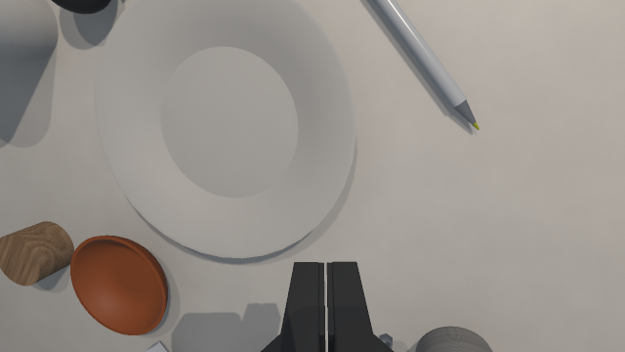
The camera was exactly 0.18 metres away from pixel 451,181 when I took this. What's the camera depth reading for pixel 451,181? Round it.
0.18 metres
